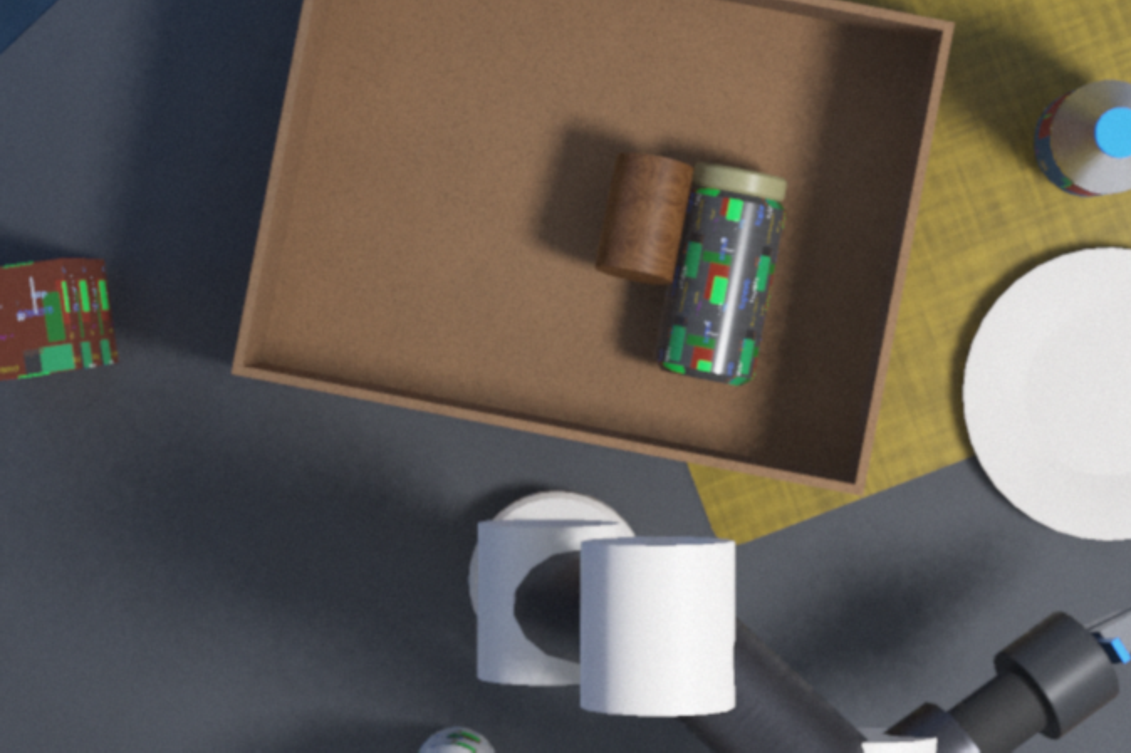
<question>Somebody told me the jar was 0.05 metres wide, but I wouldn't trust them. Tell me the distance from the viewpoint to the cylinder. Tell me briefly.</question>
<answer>2.59 metres, roughly.</answer>
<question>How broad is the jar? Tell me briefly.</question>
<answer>Roughly 0.06 metres.</answer>
